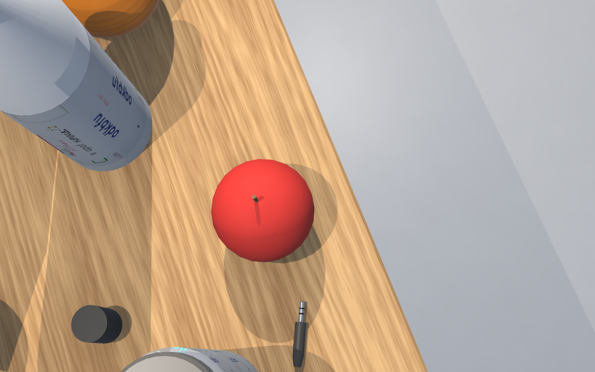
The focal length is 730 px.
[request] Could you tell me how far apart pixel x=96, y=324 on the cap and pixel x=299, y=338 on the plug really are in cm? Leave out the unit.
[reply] 13.4
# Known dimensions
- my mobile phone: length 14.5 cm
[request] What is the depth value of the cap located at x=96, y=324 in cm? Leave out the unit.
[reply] 48
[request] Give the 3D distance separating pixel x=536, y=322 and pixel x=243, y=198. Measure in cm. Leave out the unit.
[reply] 98.3
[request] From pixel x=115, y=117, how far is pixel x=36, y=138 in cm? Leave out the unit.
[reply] 10.8
